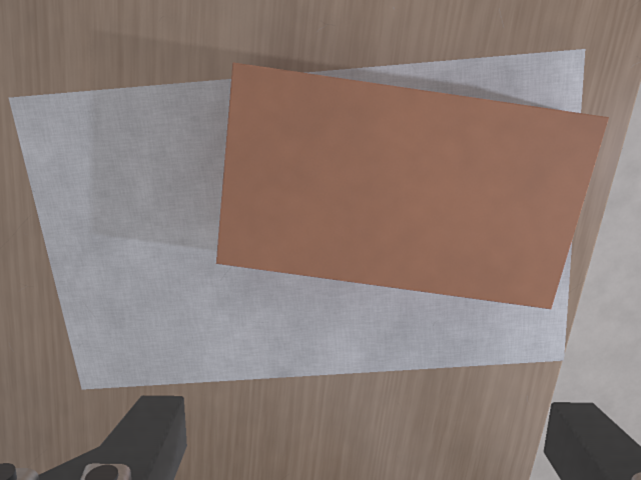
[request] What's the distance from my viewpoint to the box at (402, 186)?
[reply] about 33.5 cm
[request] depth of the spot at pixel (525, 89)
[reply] about 37.3 cm
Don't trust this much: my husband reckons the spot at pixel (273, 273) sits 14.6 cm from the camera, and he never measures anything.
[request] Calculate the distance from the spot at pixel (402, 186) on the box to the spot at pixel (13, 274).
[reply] about 32.6 cm
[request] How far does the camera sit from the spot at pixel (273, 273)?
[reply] about 41.9 cm
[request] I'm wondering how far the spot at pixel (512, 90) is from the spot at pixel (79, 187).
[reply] about 33.6 cm
